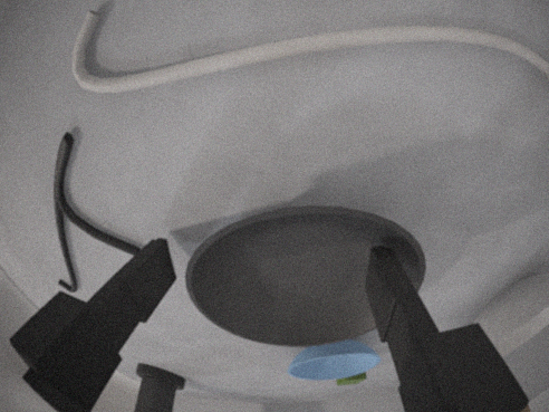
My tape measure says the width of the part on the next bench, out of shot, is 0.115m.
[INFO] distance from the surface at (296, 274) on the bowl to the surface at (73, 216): 0.146m
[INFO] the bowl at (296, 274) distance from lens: 0.138m
